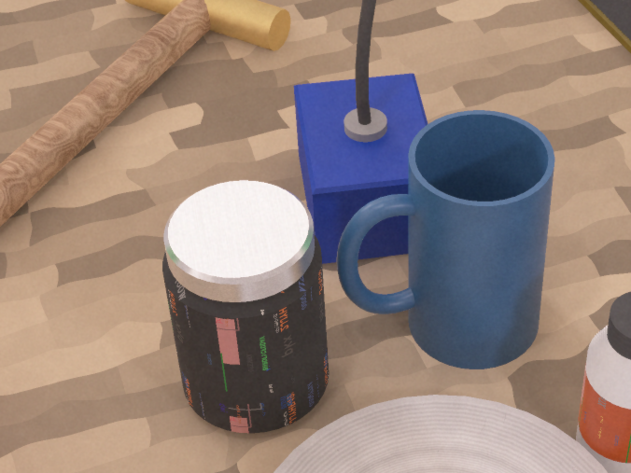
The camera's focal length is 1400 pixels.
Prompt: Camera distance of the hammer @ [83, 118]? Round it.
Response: 0.81 m

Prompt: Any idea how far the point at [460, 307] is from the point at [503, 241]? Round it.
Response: 0.05 m

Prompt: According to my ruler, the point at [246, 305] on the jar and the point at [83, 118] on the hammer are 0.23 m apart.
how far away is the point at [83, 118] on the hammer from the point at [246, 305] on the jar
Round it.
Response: 0.23 m

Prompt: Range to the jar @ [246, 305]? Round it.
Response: 0.56 m

